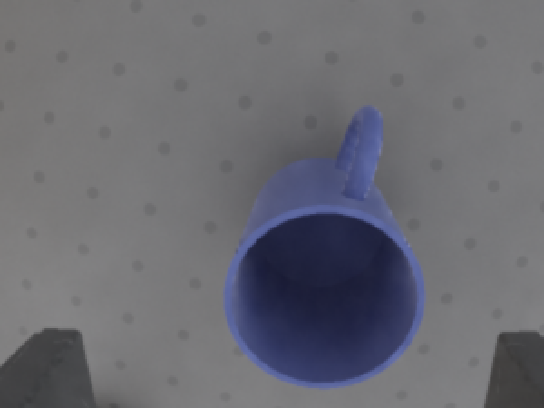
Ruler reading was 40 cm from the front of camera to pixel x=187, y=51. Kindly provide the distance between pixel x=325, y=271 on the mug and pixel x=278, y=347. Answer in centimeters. It comes to 12.1 centimeters.
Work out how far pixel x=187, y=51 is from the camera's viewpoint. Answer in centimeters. It's 40 centimeters away.
